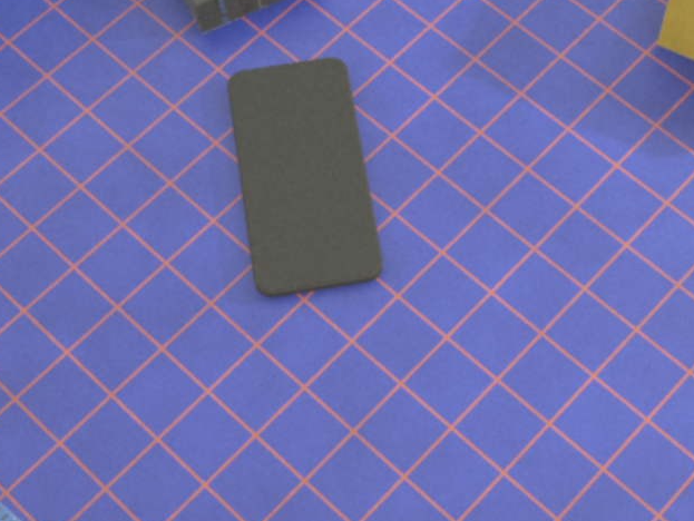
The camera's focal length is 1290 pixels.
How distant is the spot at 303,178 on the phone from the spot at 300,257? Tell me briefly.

About 0.051m apart.

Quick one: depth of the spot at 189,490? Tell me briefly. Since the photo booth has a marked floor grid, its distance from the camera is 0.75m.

Using the given value, 0.75m.

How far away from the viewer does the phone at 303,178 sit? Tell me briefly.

0.827m from the camera.

